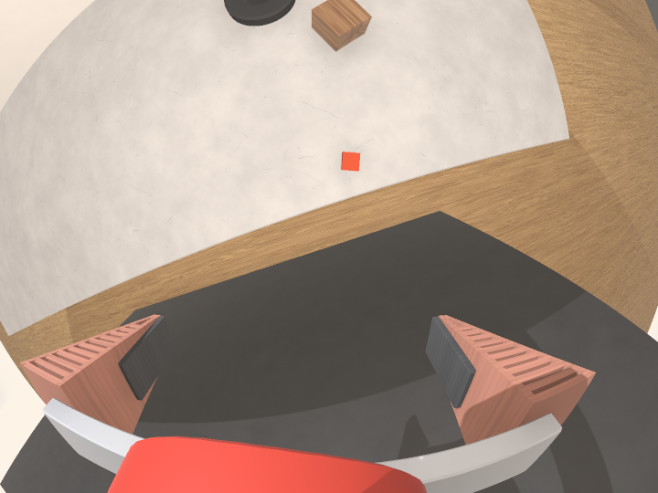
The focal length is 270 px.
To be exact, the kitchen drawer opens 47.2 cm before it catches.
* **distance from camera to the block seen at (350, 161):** 29.5 cm
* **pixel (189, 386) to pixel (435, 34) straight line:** 81 cm
